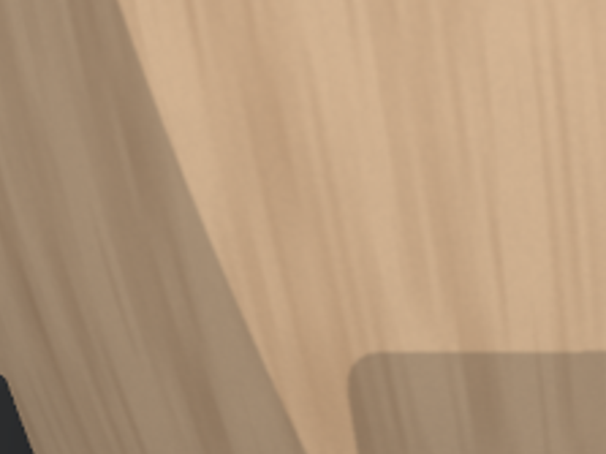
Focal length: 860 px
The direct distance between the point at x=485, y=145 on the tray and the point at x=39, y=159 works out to 4.5 centimetres.
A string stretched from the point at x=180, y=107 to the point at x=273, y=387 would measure 3.1 centimetres.
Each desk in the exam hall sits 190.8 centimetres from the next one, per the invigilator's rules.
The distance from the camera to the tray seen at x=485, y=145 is 7.5 centimetres.
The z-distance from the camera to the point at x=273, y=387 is 9 centimetres.
